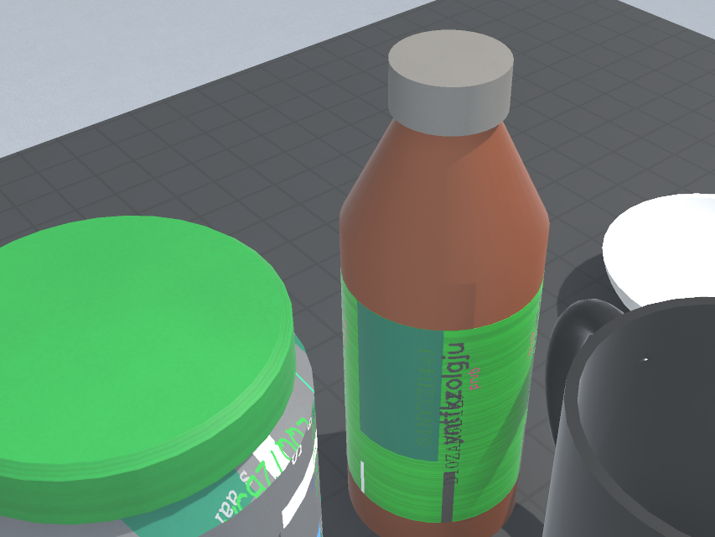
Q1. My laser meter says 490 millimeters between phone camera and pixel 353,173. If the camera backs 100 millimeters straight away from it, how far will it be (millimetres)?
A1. 590 millimeters

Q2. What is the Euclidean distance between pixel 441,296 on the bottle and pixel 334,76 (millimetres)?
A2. 332 millimeters

